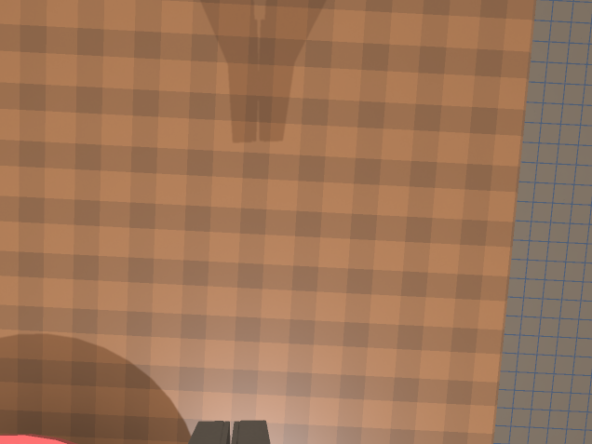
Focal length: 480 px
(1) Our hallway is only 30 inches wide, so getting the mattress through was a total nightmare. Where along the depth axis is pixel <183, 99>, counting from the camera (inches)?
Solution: 7.2
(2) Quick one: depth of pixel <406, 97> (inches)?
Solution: 7.4
